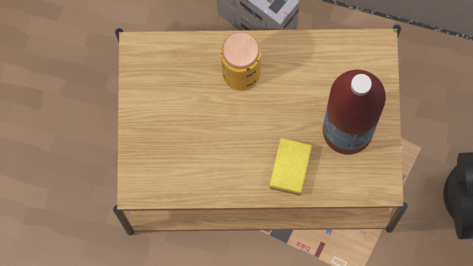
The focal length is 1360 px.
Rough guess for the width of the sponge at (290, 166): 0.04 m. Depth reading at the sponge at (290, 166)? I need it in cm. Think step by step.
True size ≈ 5.5 cm
Endpoints: (274, 163), (306, 170)
Size in the image = √((306 - 274)² + (170 - 163)²) = 33 px
Distance = focal length · true size / size in the image = 1360 · 5.5 / 33 = 226.7 cm
